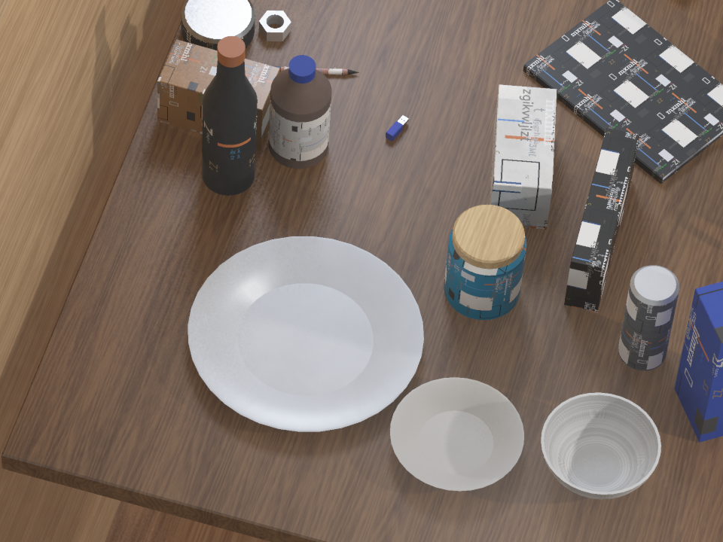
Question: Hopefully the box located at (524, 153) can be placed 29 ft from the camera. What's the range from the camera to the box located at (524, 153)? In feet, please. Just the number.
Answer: 13

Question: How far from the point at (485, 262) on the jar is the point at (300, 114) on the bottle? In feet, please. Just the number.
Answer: 1

